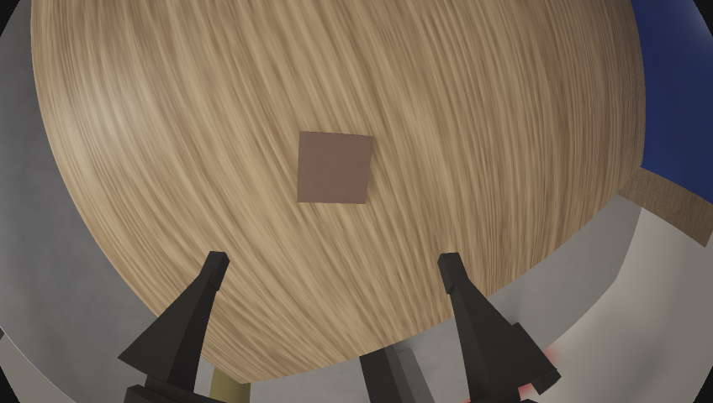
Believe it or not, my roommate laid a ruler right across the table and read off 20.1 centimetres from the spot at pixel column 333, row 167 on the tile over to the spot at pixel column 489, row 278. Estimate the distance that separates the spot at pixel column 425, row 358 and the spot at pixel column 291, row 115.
168.5 centimetres

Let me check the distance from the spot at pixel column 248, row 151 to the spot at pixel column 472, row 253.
19.9 centimetres

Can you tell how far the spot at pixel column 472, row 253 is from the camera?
20.2 centimetres

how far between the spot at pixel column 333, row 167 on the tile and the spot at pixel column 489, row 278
20.1 centimetres

